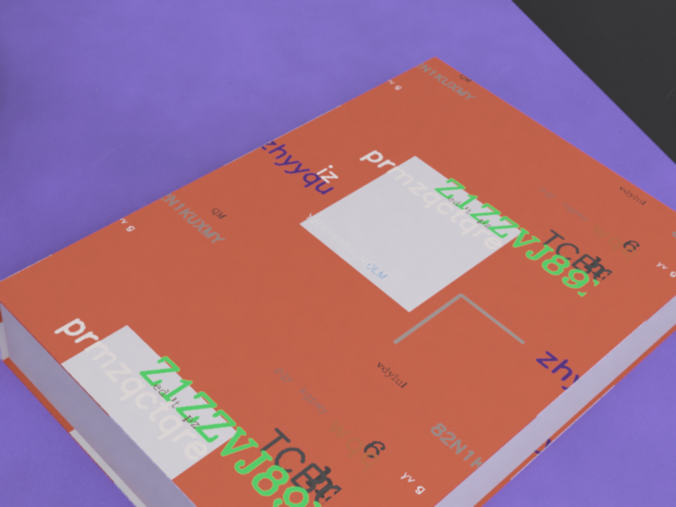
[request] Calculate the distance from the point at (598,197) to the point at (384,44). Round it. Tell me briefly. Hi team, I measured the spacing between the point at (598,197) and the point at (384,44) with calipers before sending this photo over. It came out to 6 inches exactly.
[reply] 6 inches
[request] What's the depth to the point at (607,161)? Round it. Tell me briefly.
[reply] The depth is 17 inches.
